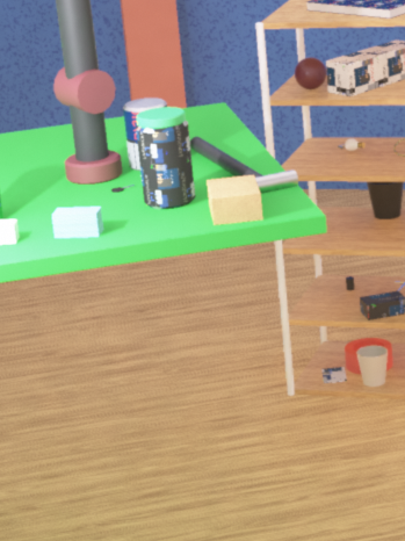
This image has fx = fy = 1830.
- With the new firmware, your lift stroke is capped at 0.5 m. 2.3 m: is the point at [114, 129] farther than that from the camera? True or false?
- True.
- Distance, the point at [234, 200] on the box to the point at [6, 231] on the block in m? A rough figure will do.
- Roughly 0.3 m.
